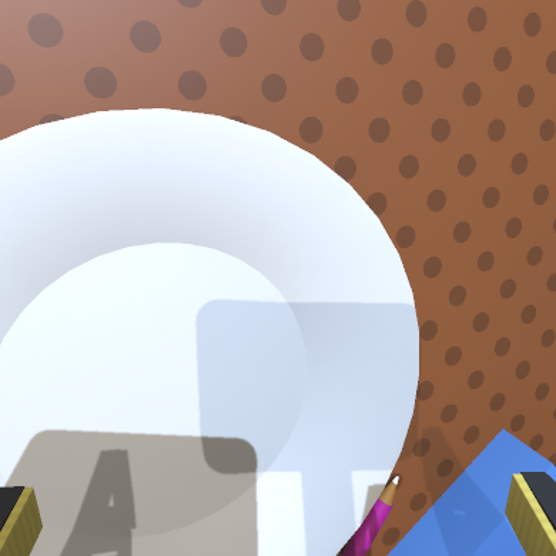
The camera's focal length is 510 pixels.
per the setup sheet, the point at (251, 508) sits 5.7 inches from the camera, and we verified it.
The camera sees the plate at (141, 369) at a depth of 4.9 inches.
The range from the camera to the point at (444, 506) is 6.9 inches.
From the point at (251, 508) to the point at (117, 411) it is 1.9 inches.
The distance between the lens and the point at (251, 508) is 5.7 inches.
